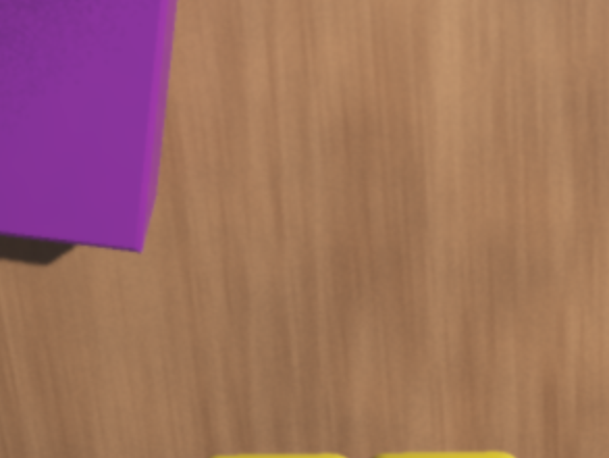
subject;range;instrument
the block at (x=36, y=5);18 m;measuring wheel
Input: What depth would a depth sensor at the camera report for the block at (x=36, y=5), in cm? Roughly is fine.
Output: It looks closer to 18 cm, so I'd double-check that 18 m.
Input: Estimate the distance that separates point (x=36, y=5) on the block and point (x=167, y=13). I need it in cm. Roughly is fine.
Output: Around 2 cm.
